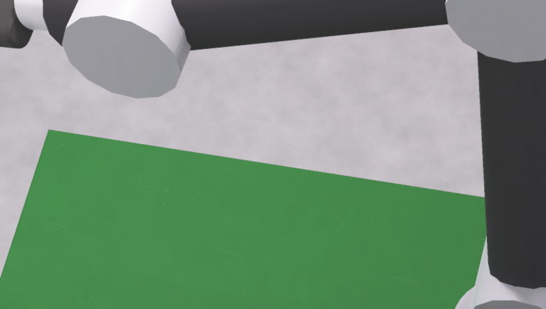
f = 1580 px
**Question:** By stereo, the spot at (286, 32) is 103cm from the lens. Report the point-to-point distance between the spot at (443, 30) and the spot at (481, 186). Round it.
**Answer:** 29cm

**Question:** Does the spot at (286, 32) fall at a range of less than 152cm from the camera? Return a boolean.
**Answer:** true

